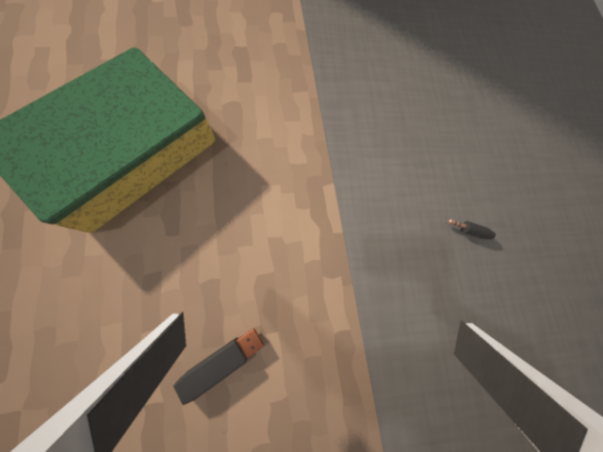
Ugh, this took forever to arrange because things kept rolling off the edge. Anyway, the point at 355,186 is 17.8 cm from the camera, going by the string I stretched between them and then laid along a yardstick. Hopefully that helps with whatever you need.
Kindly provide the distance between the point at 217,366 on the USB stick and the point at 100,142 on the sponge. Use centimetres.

Approximately 15.4 cm.

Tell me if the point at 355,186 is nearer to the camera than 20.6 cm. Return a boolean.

True

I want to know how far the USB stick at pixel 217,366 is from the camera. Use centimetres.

Approximately 12.9 cm.

